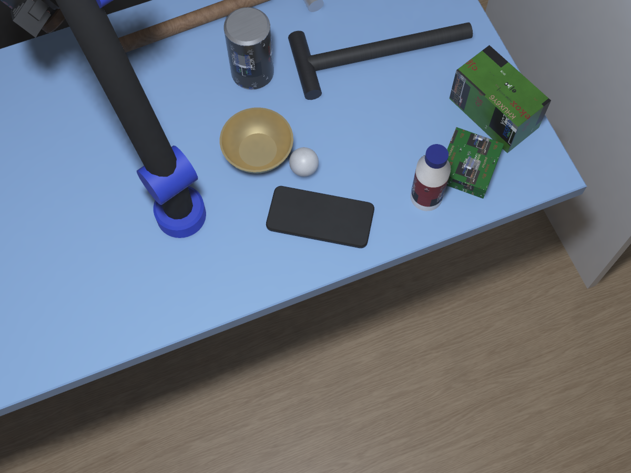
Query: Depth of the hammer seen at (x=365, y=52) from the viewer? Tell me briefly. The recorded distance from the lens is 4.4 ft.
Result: 4.4 ft.
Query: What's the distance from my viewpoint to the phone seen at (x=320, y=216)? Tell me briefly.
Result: 4.1 ft from the camera.
